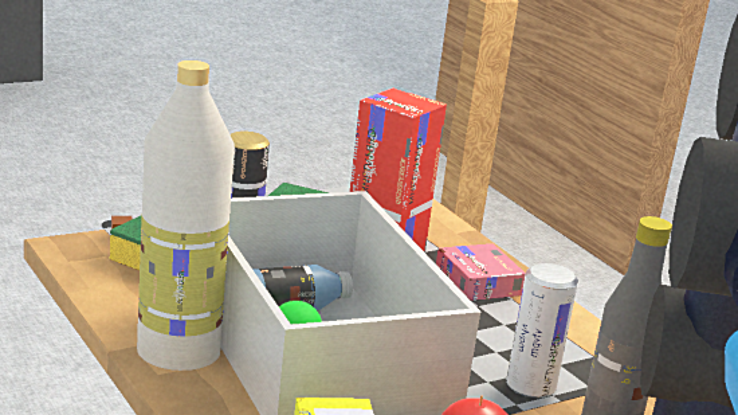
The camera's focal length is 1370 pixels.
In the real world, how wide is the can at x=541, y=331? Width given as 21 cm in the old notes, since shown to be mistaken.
5 cm.
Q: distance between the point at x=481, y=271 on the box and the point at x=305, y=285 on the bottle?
23 cm.
